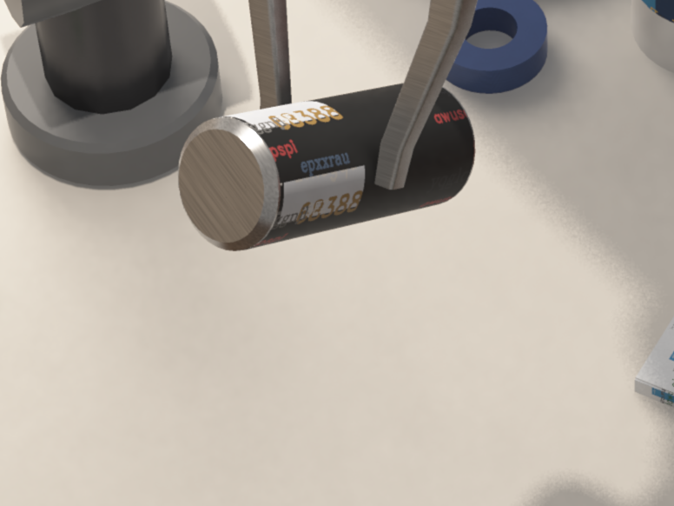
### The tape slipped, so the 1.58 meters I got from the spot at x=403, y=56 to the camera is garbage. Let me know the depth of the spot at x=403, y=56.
1.83 meters

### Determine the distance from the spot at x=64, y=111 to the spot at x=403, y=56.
0.2 meters

